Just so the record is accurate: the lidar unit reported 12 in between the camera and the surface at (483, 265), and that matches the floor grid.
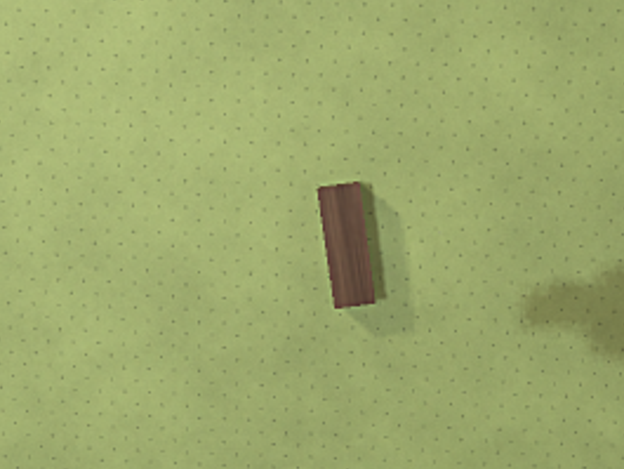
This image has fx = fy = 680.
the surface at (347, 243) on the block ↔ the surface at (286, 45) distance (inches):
3
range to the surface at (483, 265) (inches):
12
